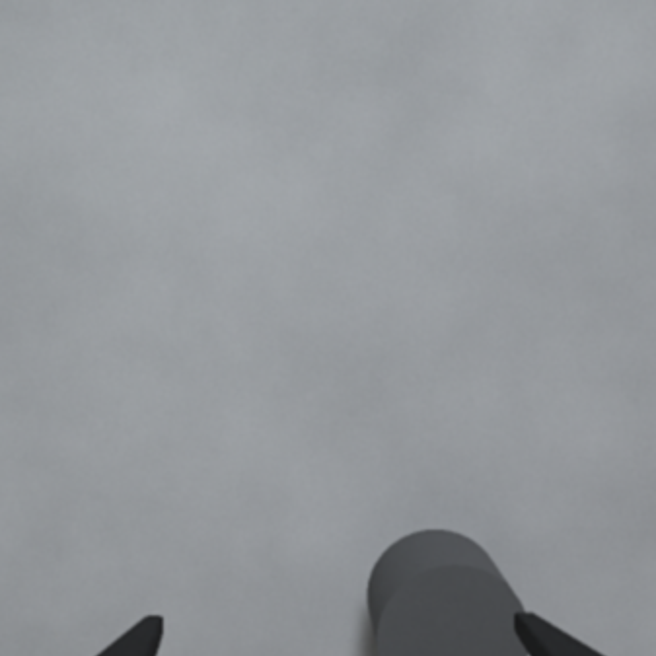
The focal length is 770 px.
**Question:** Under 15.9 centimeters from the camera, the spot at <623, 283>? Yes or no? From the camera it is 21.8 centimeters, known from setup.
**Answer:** no

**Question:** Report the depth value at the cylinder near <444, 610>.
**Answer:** 19.6 centimeters

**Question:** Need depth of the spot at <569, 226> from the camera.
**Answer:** 21.6 centimeters

